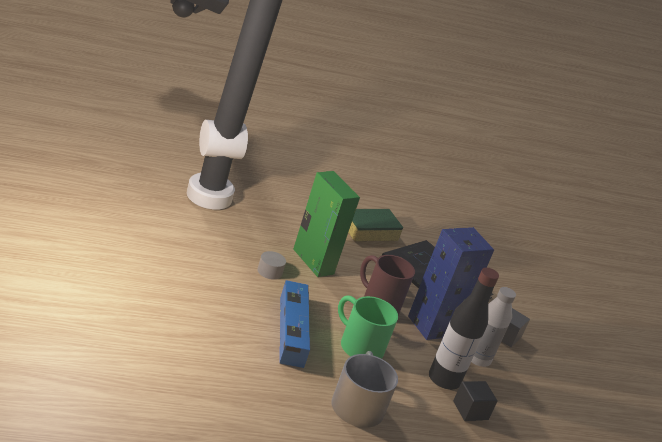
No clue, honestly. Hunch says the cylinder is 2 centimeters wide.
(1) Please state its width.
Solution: 5 centimeters
